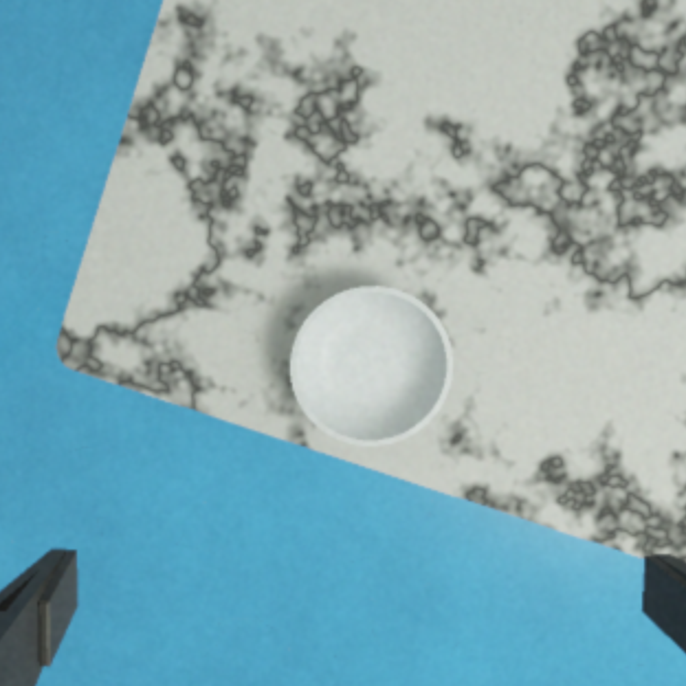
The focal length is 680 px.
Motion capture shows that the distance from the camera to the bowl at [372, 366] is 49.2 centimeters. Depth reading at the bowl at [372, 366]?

Depth: 49.2 centimeters.

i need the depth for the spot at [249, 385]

The depth is 48.8 centimeters.

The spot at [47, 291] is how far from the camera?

Depth: 45.7 centimeters.

